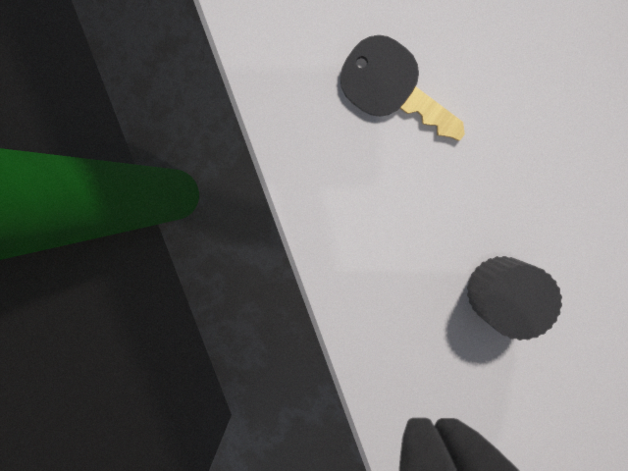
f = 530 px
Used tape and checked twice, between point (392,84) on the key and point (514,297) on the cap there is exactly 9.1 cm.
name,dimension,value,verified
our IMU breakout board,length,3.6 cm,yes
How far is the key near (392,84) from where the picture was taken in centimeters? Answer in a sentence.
The camera is 20.3 cm from the key near (392,84).
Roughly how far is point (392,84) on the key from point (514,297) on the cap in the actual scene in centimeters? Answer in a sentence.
It comes to 9.1 cm.
